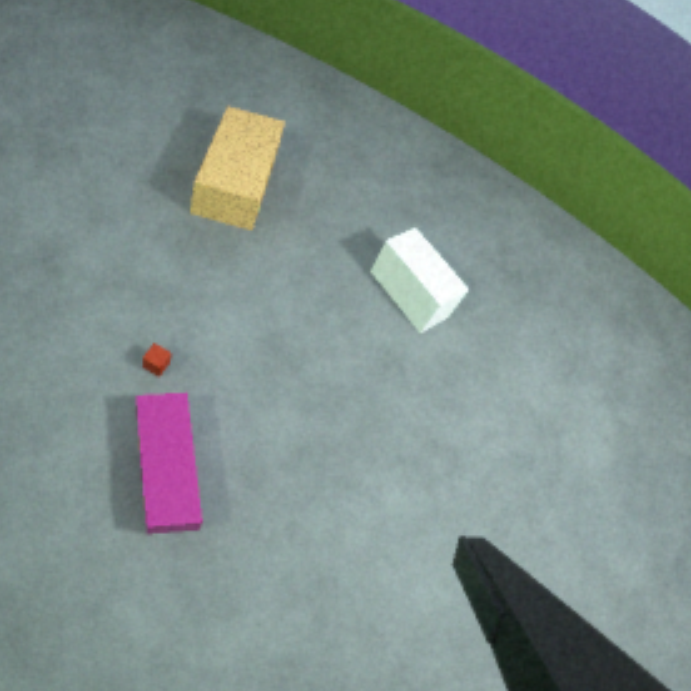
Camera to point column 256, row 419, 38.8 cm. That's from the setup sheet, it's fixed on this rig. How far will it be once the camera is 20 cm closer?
18.8 cm
